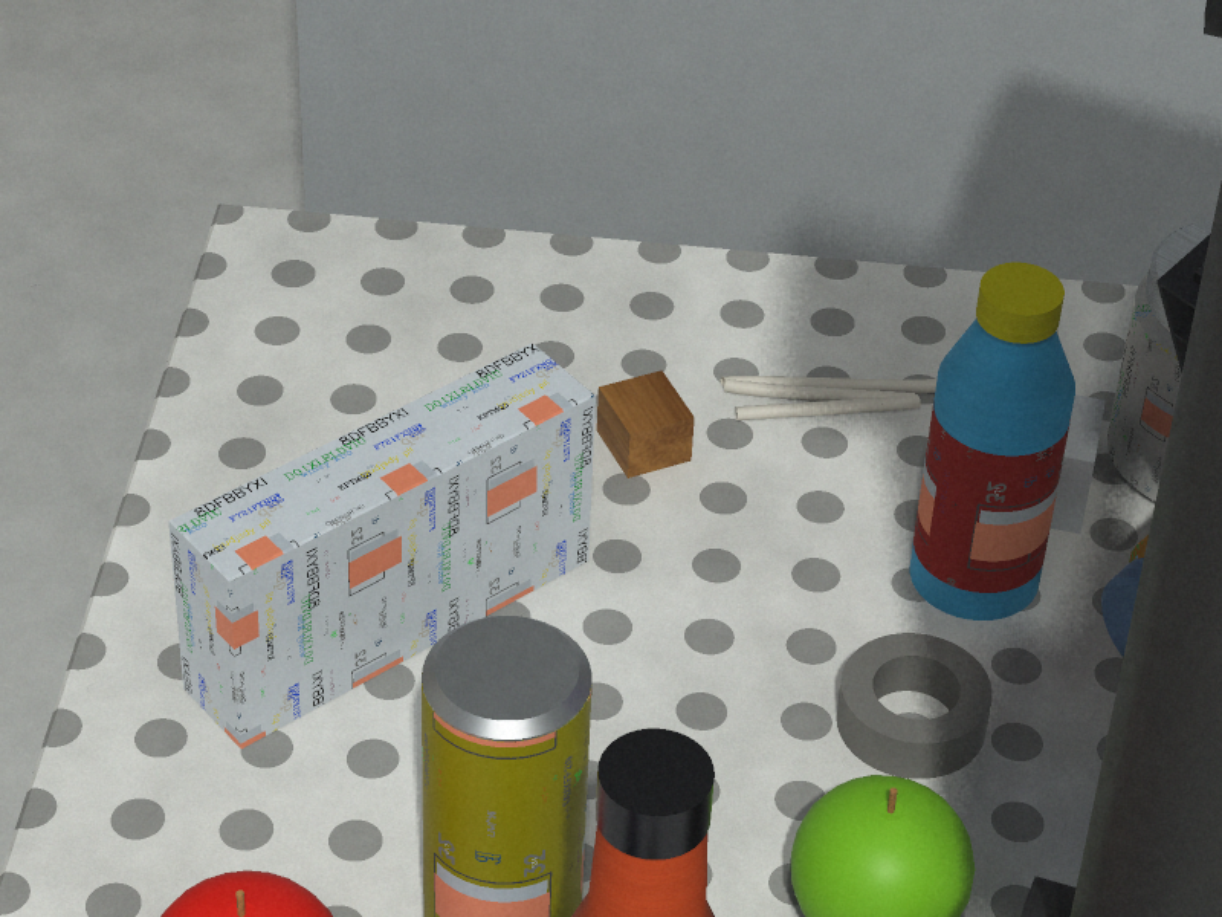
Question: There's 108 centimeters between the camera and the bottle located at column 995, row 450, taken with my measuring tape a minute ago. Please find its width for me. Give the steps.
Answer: Depth ≈ 108.0 cm (as stated)
Edge pixels: (928, 429), (1064, 452)
Size in pixels = √((1064 - 928)² + (452 - 429)²) = 138 px
Focal length ≈ 2940 px
Physical size = depth × size in pixels / focal length = 108.0 × 138 / 2940 = 5.1 cm
